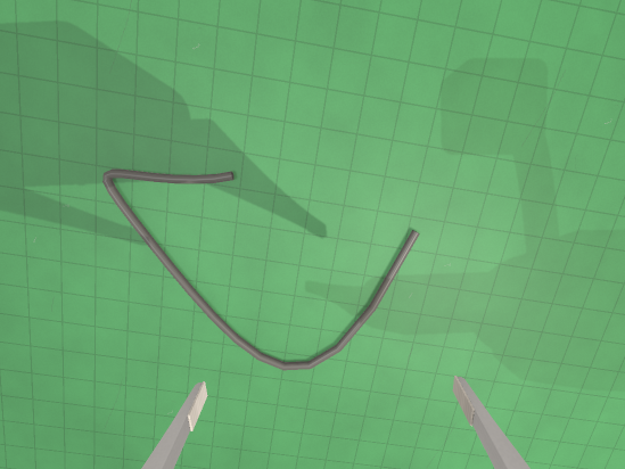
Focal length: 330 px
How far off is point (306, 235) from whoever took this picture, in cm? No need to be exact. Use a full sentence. Along the camera's viewing axis, point (306, 235) is 19 cm out.
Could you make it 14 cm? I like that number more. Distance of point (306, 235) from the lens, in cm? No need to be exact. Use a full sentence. The depth of point (306, 235) is 19 cm.
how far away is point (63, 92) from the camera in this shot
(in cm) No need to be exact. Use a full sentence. Relative to the camera, point (63, 92) sits at a depth of 18 cm.
